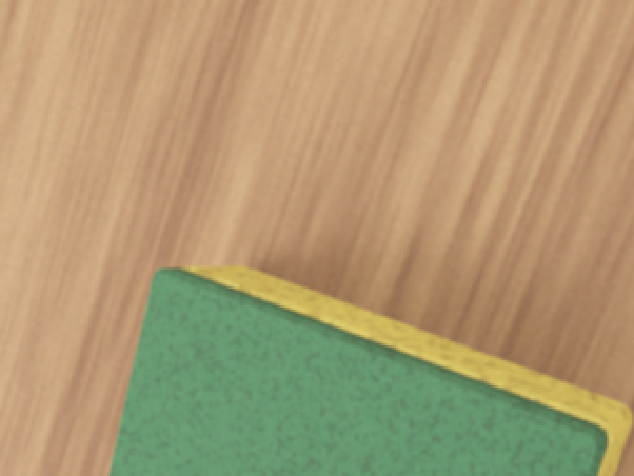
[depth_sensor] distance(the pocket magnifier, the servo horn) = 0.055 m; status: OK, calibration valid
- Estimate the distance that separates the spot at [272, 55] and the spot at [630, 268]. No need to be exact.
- 0.08 m
